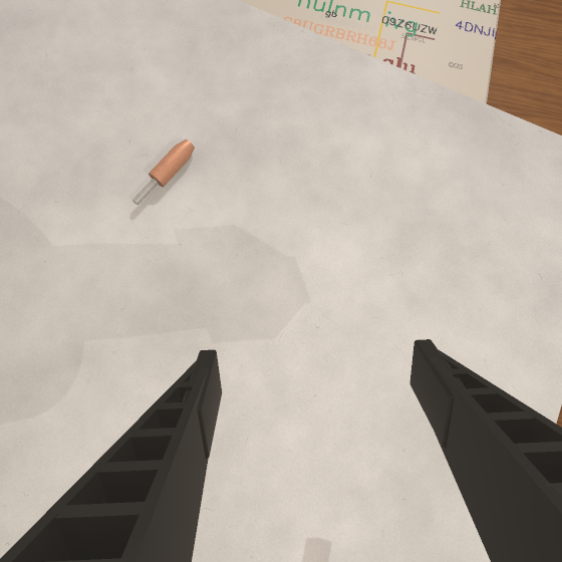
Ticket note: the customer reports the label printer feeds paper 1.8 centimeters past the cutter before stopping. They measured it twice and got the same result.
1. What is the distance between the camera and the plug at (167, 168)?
about 21.4 centimeters
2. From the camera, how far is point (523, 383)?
about 20.2 centimeters
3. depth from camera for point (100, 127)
about 23 centimeters
